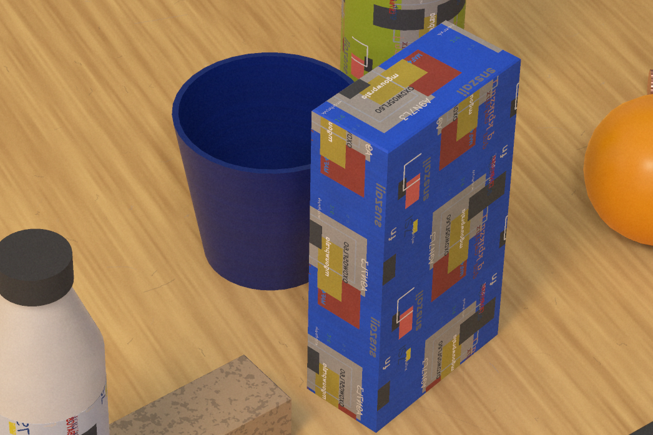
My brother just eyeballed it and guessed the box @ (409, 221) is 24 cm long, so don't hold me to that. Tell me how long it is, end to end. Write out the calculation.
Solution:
Depth ≈ 105.3 cm
Endpoints: (387, 422), (420, 37)
Size in the image = √((420 − 387)² + (422 − 37)²) = 386 px
Focal length ≈ 2430 px
True size = depth × size in the image ÷ focal length = 105.3 × 386 ÷ 2430 = 16.7 cm
